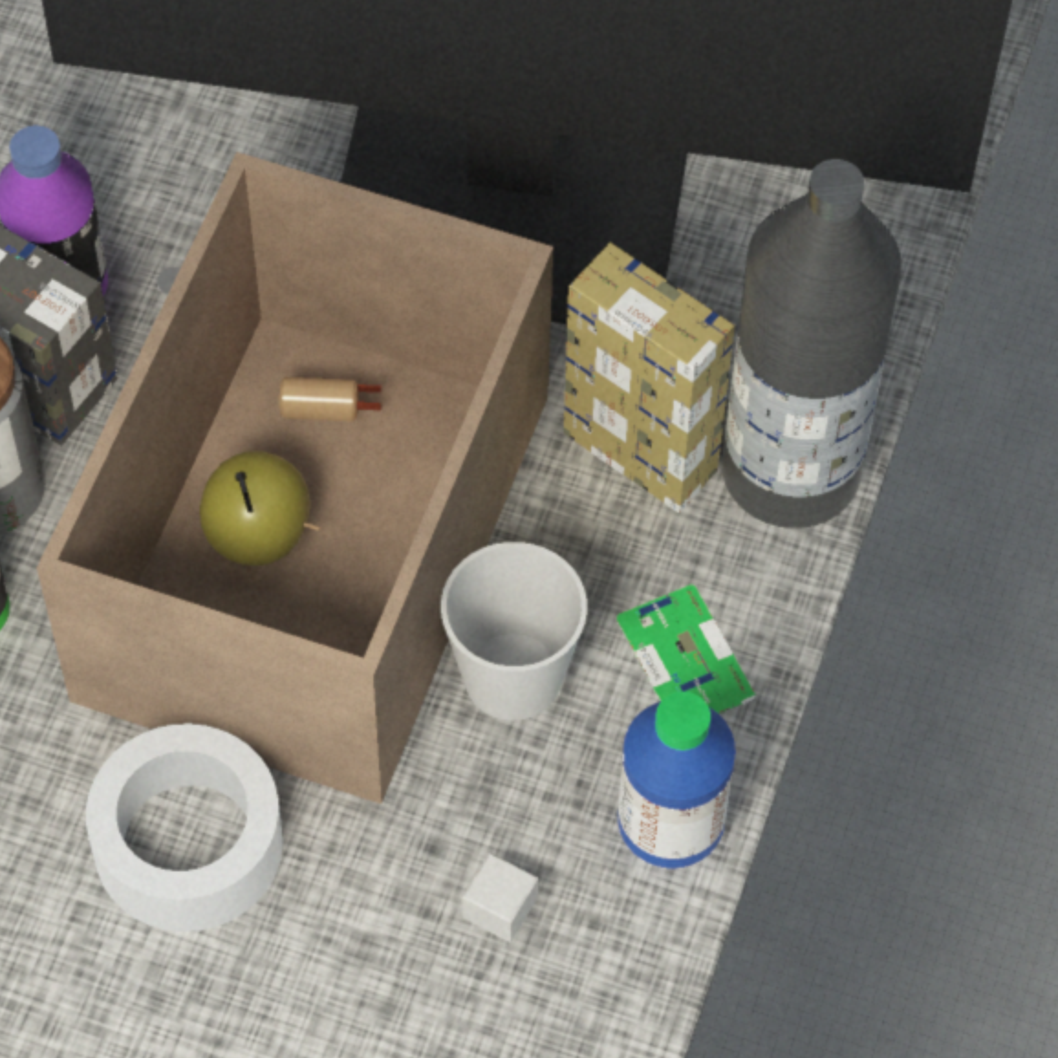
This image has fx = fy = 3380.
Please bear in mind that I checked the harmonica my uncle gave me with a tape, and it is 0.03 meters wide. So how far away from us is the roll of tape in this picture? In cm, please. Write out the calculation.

Physical size ~ 10.9 cm
Edge pixels: (92, 850), (277, 804)
Size in the image = sqrt((277 - 92)**2 + (850 - 804)**2) = 191 px
Depth = focal length * physical size / size in the image = 3380 * 10.9 / 191 = 192.9 cm
